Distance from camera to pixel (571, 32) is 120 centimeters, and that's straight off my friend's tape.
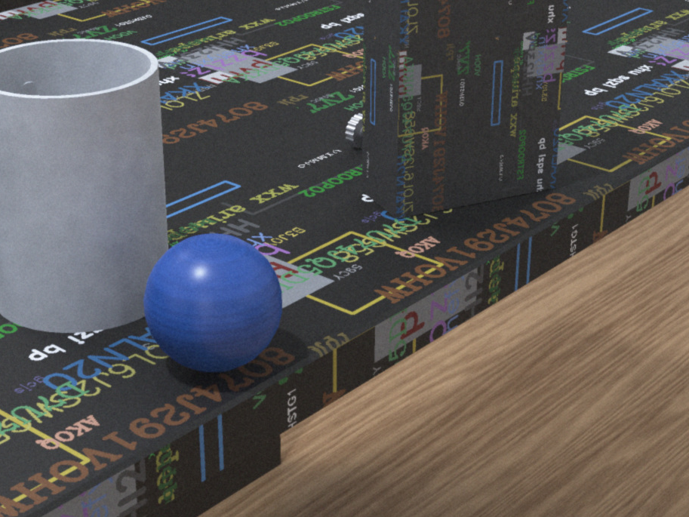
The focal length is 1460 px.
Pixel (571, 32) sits 120 centimeters from the camera.
